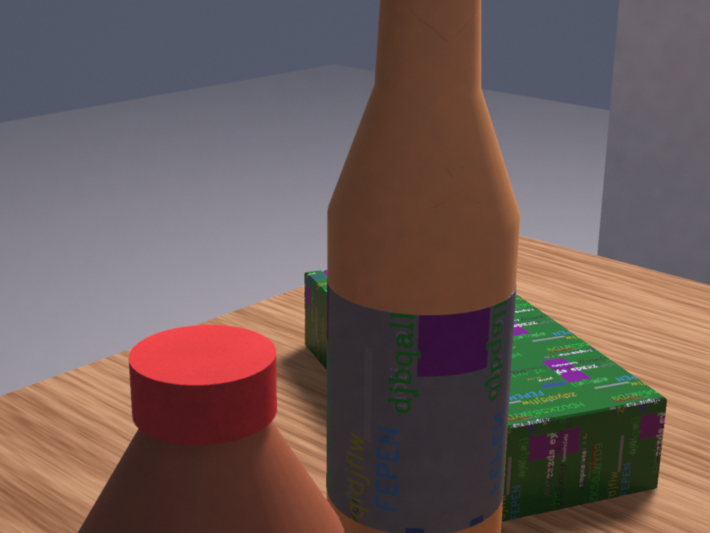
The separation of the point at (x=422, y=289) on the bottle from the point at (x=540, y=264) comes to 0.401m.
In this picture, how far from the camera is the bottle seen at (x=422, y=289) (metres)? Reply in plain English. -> 0.331m from the camera.
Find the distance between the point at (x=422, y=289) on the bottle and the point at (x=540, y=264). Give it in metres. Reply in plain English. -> I get 0.401m.
